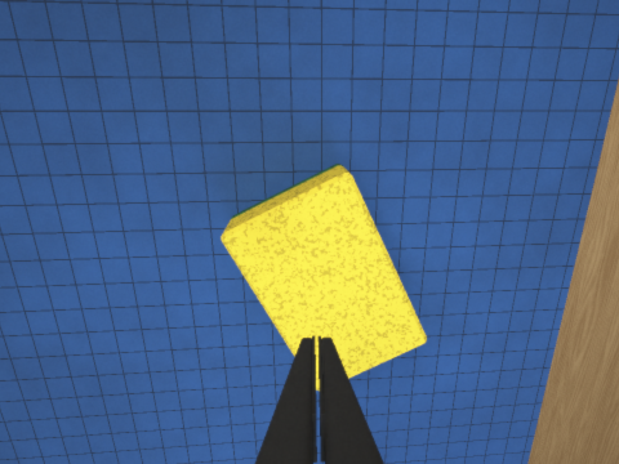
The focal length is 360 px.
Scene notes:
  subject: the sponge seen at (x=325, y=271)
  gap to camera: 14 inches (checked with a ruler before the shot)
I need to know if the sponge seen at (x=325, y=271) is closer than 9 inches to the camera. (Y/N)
N

